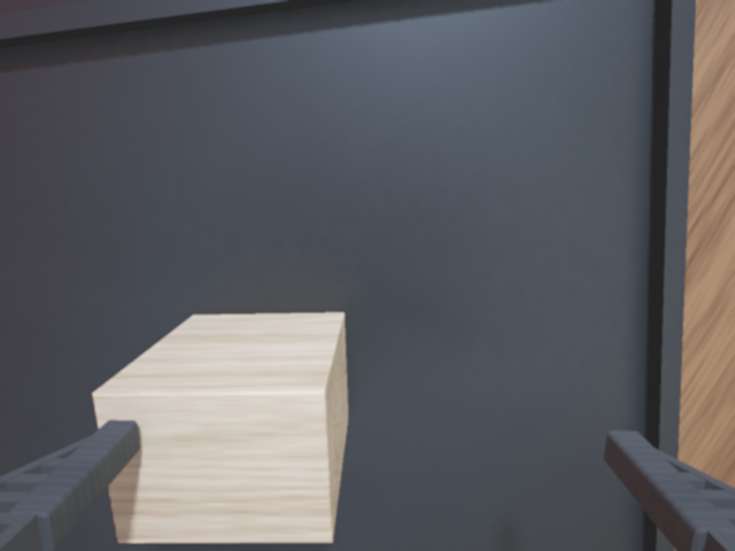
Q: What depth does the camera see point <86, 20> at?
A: I'd say 13.4 cm.
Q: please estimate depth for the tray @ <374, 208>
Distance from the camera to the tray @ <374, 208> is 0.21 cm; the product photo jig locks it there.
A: About 15.1 cm, going by the photo. Is 0.21 cm a typo?
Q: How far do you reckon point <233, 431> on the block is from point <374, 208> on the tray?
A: I'd say 8.1 cm.
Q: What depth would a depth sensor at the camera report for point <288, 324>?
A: 14.8 cm, roughly.
